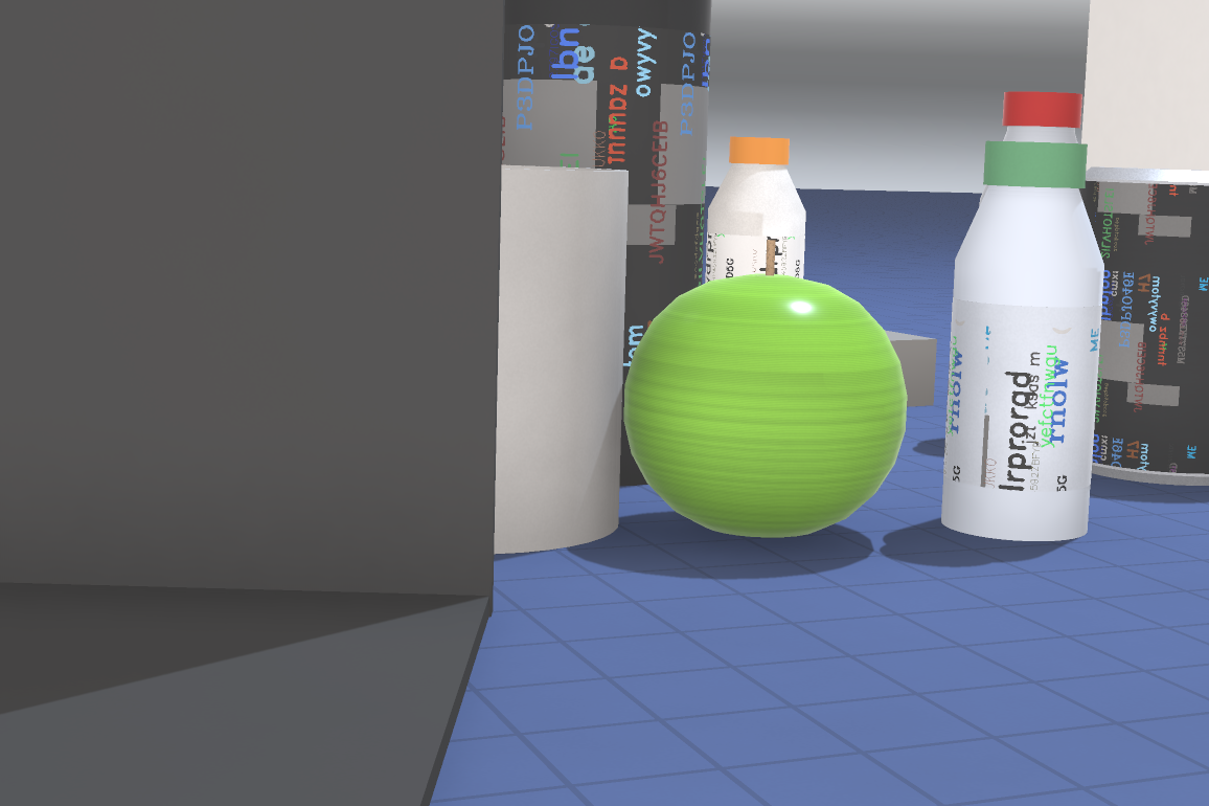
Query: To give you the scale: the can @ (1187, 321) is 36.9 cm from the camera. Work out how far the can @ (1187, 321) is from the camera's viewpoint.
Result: 36.9 cm.
